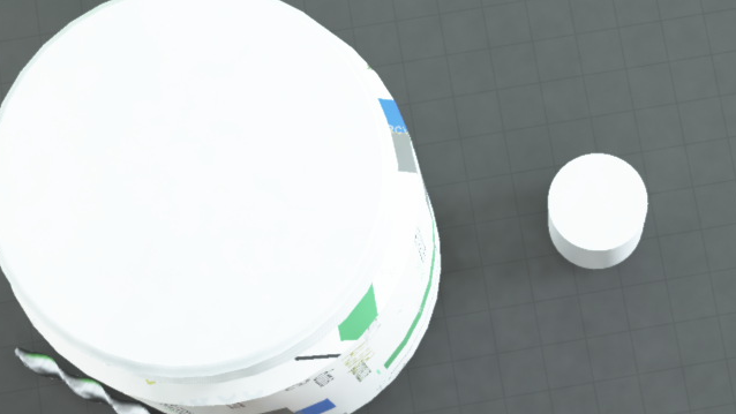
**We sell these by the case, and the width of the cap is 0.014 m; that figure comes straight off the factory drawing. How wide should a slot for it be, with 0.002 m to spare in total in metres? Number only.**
0.016

